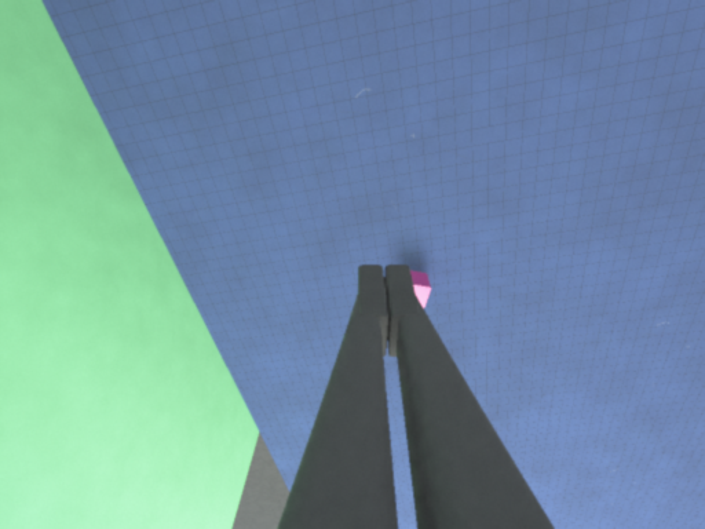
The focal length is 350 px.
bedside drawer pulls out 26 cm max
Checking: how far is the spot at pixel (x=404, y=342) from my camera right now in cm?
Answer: 10
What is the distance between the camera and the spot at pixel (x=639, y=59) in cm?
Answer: 26
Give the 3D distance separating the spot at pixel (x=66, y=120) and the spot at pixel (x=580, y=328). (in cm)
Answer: 80
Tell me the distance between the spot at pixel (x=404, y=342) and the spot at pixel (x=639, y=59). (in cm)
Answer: 30
